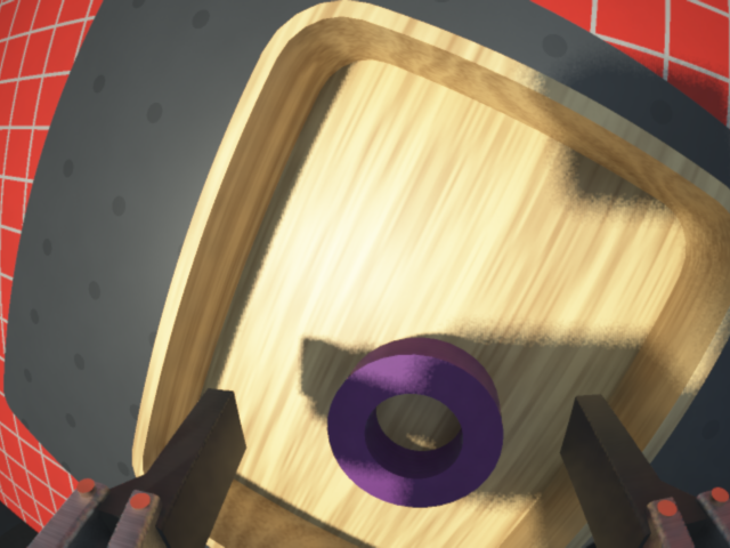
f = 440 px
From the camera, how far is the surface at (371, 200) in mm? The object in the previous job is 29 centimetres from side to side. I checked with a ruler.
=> 145 mm.
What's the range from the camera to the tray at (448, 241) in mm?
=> 141 mm.
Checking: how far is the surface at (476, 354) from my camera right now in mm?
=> 143 mm.
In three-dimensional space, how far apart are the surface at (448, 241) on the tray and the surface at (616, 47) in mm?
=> 93 mm.
